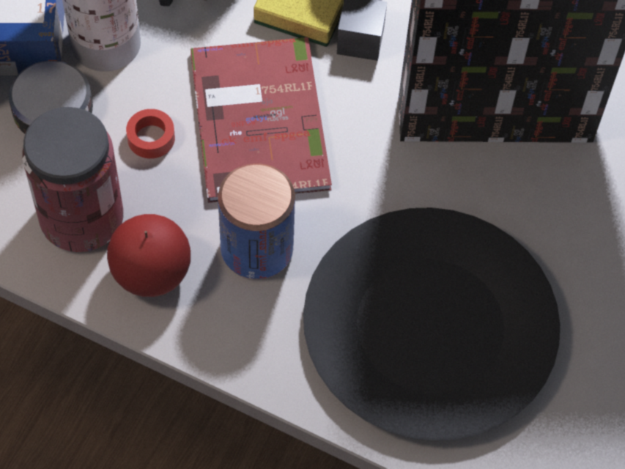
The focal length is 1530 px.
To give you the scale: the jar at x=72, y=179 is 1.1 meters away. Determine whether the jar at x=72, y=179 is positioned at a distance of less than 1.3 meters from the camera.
Yep
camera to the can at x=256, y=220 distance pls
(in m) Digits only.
1.1
